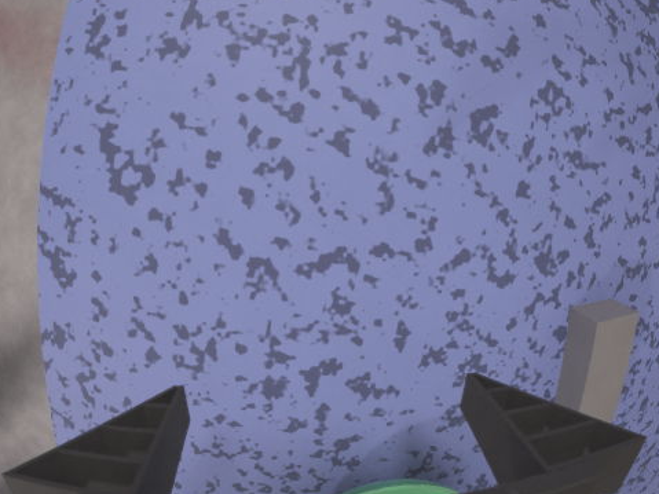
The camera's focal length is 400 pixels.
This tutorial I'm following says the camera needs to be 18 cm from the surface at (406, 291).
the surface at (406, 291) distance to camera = 19 cm
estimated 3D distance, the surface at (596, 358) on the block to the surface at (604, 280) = 5 cm
